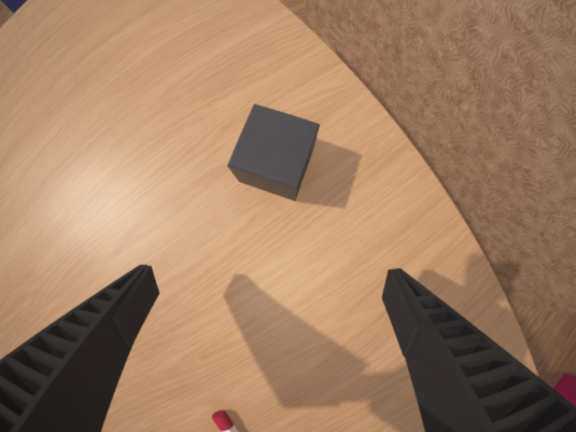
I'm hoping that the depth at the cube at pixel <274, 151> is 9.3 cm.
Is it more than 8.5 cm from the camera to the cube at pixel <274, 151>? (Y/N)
Y.

